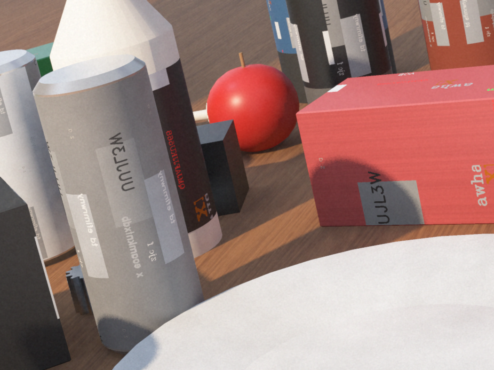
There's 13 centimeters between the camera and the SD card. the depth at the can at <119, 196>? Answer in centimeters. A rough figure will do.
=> 58 centimeters.
